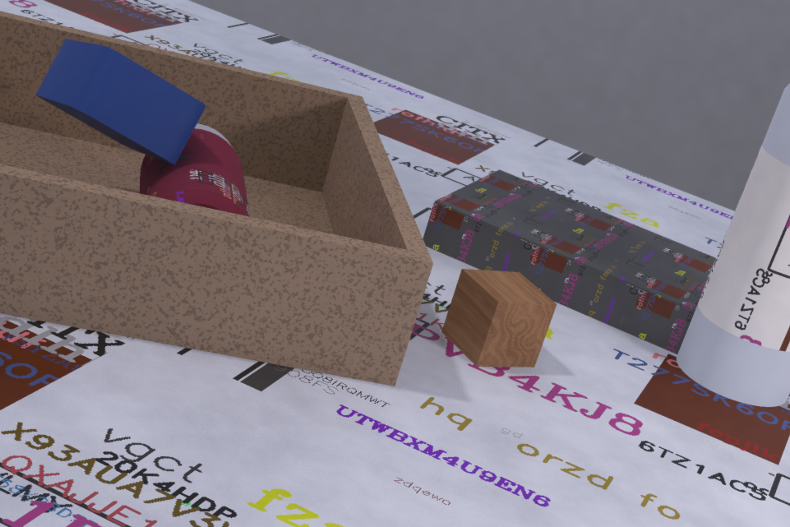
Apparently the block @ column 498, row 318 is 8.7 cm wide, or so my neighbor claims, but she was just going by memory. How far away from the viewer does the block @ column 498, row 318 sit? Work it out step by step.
True size ≈ 5.9 cm
Endpoints: (451, 303), (545, 335)
Size in the image = √((545 - 451)² + (335 - 303)²) = 99 px
Focal length ≈ 1450 px
Depth = focal length × true size / size in the image = 1450 × 5.9 / 99 = 86.4 cm
